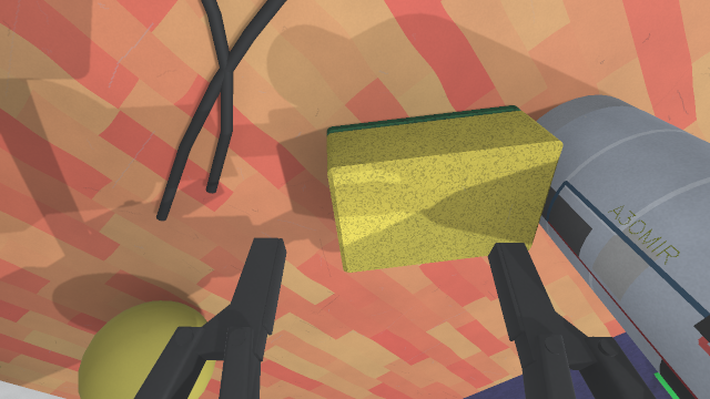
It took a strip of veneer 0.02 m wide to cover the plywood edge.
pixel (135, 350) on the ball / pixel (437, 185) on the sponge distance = 0.173 m
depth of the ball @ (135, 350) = 0.174 m
